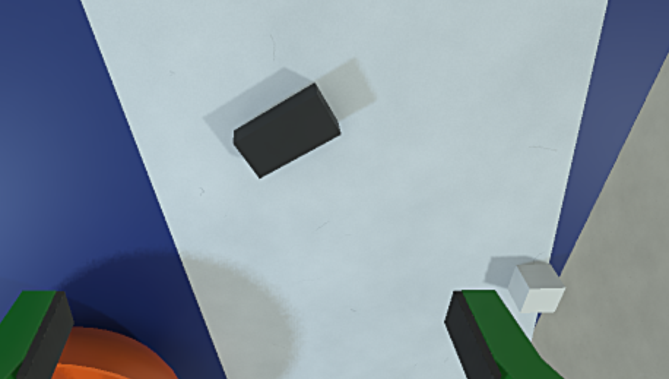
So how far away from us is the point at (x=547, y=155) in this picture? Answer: 26.6 centimeters.
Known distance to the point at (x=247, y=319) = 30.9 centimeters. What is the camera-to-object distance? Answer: 30.9 centimeters.
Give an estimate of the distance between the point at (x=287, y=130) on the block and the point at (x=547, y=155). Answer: 12.9 centimeters.
